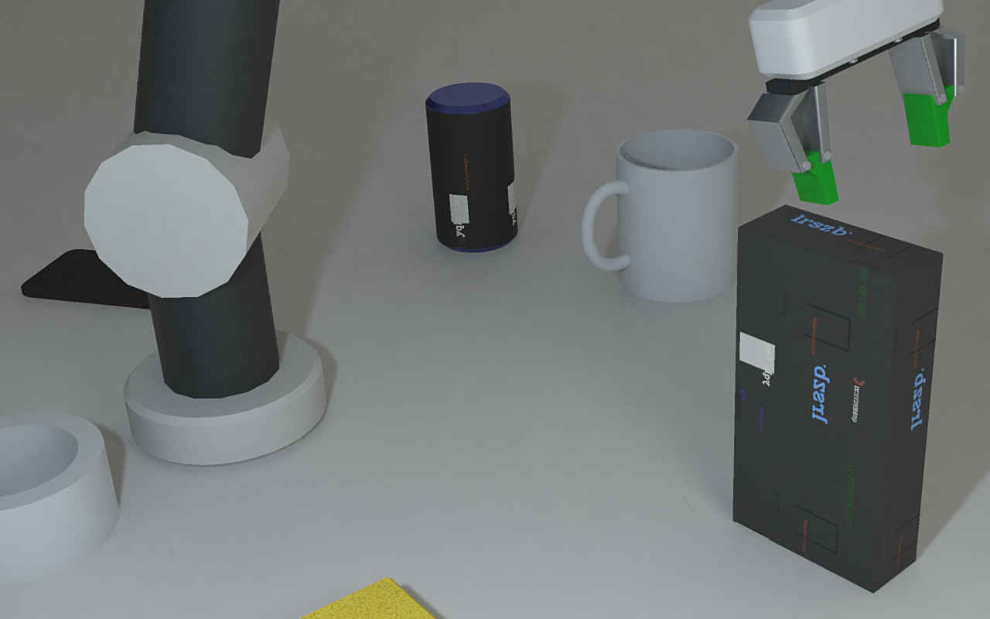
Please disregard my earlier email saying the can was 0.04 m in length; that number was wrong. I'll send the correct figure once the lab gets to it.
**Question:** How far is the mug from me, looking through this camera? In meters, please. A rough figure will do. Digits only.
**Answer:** 1

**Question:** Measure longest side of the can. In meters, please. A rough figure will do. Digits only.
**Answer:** 0.13

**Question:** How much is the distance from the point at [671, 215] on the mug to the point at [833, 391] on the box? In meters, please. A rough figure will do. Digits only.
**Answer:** 0.32

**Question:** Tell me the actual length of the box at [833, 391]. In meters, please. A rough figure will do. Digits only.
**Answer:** 0.18

